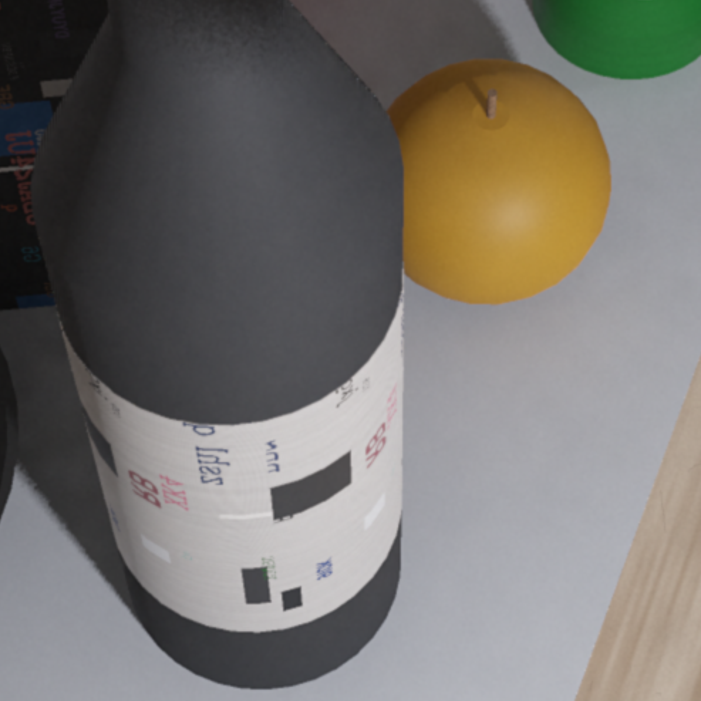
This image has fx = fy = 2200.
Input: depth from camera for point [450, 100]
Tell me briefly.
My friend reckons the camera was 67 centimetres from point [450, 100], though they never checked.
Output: The depth of point [450, 100] is 60.7 centimetres.
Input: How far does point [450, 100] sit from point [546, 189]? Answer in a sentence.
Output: Measured in 3D, the distance from point [546, 189] to point [450, 100] is 3.7 centimetres.
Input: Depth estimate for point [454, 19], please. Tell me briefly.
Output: The depth at point [454, 19] is 70.1 centimetres.
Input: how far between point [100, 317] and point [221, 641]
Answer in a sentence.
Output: The vector from point [100, 317] to point [221, 641] has a length of 15.2 centimetres.
